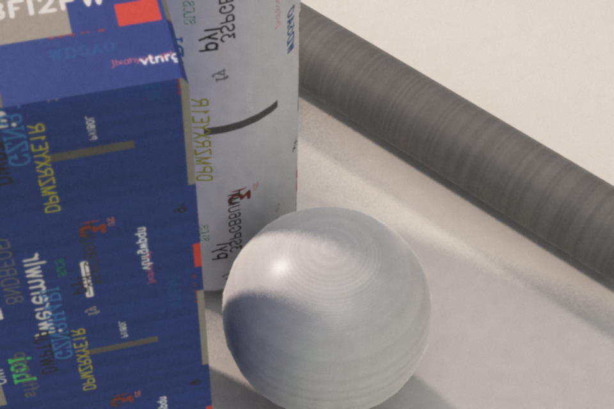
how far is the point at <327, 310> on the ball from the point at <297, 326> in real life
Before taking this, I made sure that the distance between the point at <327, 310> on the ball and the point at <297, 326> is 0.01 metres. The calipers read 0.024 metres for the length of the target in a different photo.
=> 0.01 metres.
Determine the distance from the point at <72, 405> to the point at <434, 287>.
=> 0.195 metres.
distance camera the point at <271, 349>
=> 0.403 metres.
